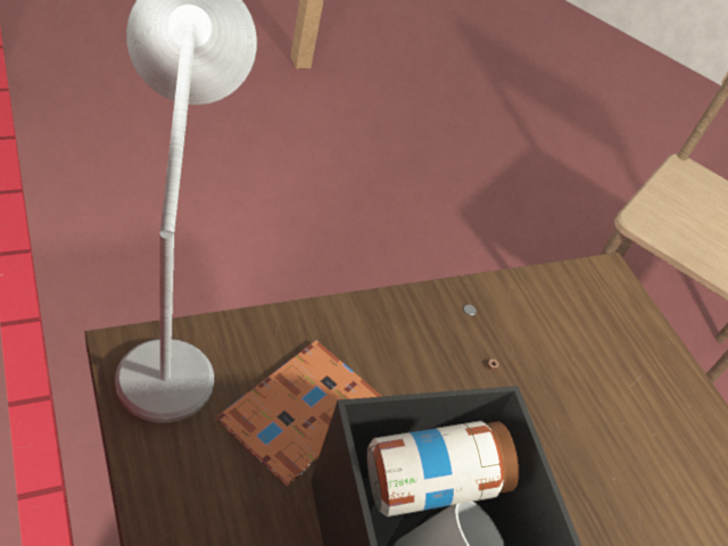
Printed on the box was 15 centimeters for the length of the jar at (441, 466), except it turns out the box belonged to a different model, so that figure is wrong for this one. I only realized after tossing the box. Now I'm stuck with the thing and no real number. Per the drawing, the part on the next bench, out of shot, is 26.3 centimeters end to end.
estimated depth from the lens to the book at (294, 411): 96.6 centimeters
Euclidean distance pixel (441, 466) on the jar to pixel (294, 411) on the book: 27.1 centimeters
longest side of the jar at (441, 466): 14 centimeters
